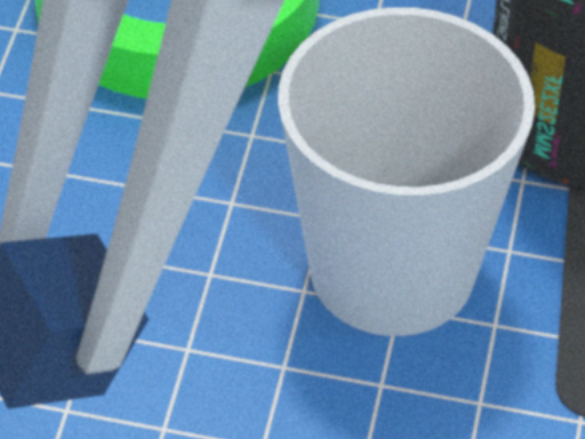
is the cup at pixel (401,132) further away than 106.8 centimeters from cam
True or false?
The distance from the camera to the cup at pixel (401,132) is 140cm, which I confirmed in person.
true
